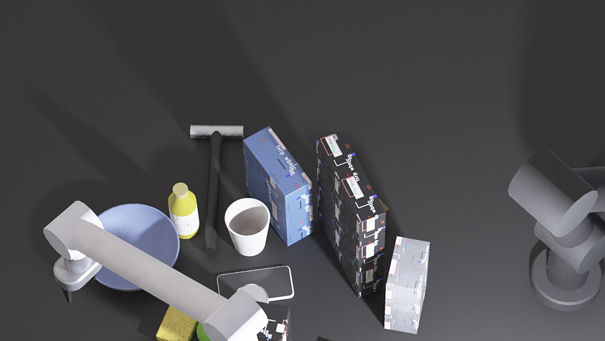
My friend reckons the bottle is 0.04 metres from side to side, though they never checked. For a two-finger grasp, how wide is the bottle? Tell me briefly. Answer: roughly 0.06 metres
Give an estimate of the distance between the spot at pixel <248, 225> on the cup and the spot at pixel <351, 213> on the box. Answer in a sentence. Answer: I'd say 0.35 metres.
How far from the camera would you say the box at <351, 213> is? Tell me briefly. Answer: 3.46 metres from the camera.
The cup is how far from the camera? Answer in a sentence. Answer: It's roughly 3.75 metres from the lens.
